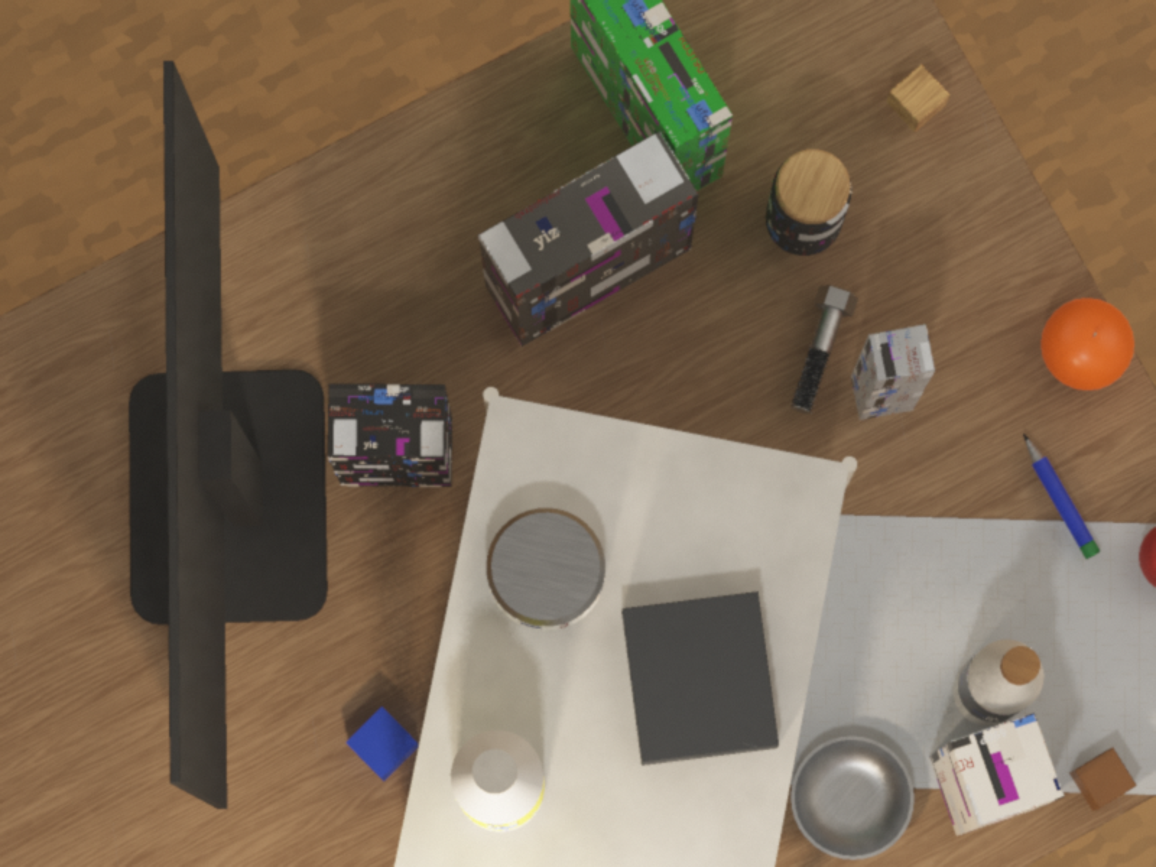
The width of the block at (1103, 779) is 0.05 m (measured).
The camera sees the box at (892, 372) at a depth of 3.28 m.
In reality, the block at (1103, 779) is 0.05 m wide.
